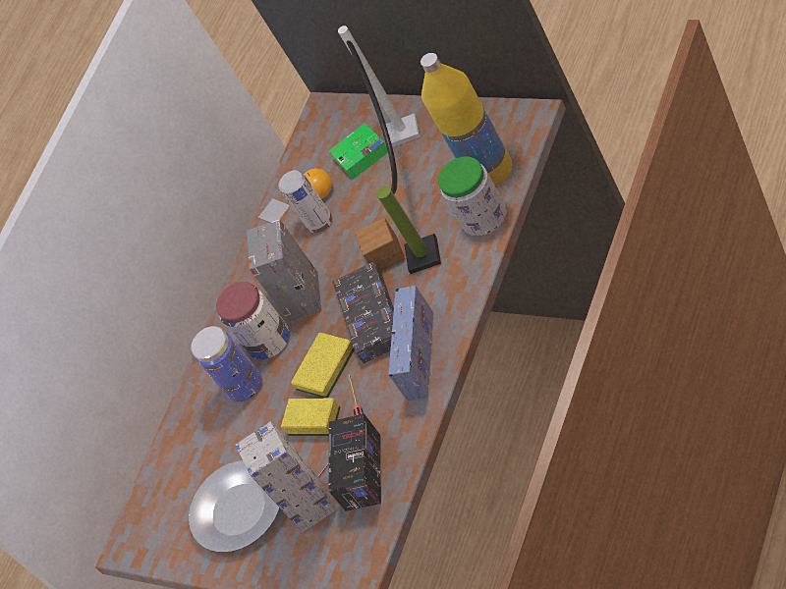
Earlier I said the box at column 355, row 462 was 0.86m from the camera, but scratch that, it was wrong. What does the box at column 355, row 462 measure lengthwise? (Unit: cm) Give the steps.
Depth ≈ 295.6 cm
Edges: (354, 416), (354, 508)
Apparent size = 508 - 416 = 92 px
Focal length ≈ 1780 px
Physical size = depth * apparent size / focal length = 295.6 * 92 / 1780 = 15.3 cm
